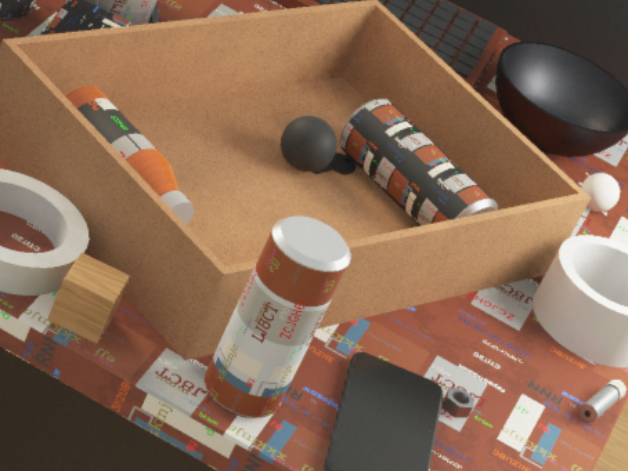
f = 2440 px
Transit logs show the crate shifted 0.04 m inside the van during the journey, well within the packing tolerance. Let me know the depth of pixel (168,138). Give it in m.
1.82

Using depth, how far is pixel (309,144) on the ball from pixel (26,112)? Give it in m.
0.24

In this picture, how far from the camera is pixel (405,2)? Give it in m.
2.12

